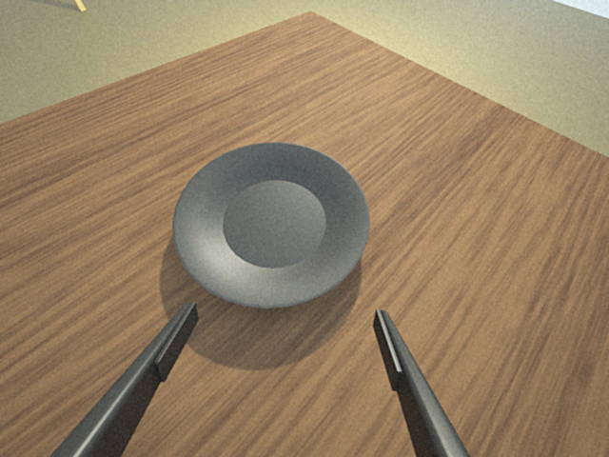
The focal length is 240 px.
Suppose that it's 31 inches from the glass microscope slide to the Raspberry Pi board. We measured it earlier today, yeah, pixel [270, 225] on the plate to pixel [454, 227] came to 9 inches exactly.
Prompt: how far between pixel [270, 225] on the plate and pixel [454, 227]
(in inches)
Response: 9 inches.

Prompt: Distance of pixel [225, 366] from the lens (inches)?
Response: About 9 inches.

